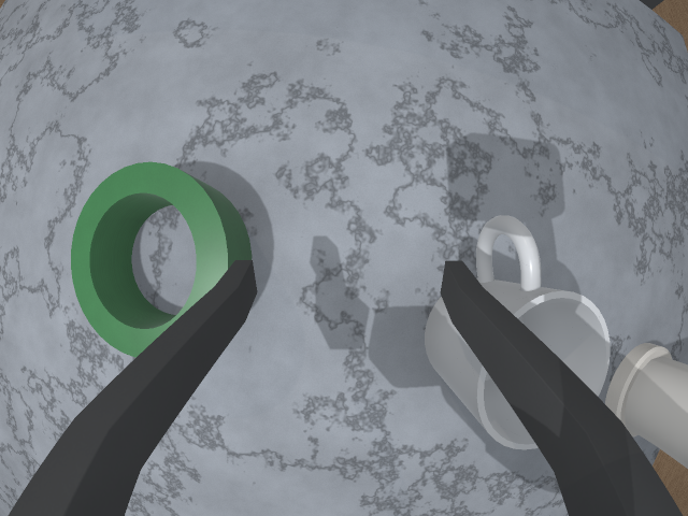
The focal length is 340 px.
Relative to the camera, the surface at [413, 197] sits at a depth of 21.1 cm.
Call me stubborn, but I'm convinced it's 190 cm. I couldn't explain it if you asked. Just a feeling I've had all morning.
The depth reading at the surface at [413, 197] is 21.1 cm.
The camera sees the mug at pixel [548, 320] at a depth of 17.5 cm.
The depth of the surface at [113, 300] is 17.3 cm.
